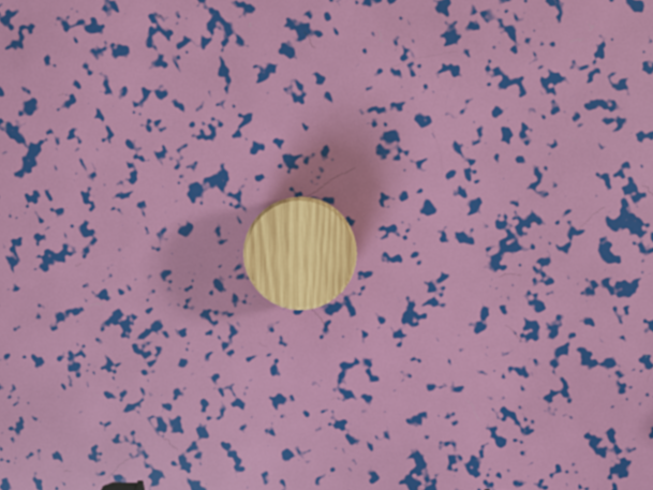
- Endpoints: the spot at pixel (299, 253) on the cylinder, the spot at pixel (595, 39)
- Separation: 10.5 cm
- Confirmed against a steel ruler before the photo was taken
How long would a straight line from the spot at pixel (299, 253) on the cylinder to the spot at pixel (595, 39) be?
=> Using the given value, 10.5 cm.
